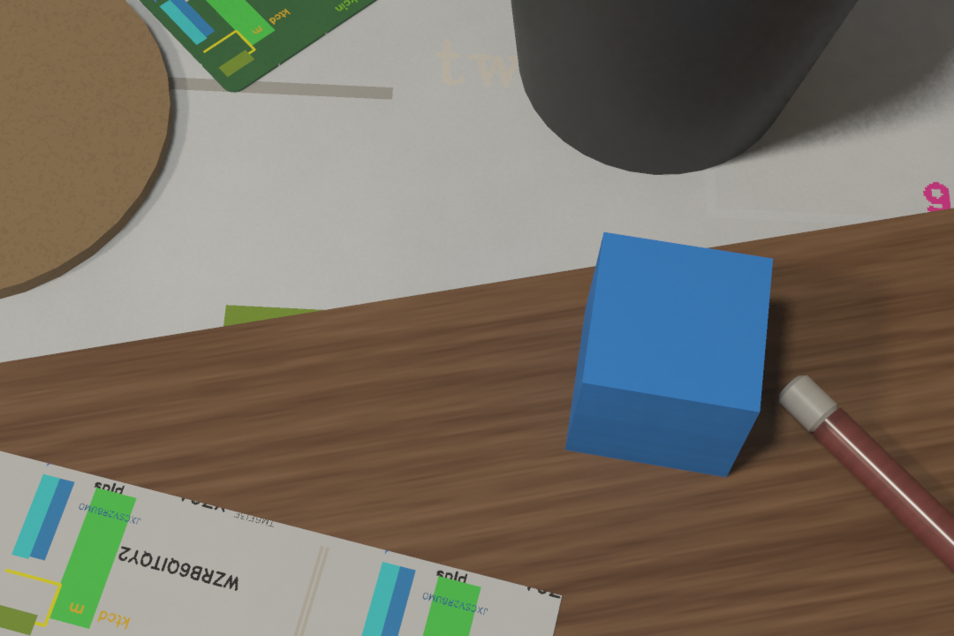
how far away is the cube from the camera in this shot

12 in

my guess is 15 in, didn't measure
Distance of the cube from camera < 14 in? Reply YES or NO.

YES

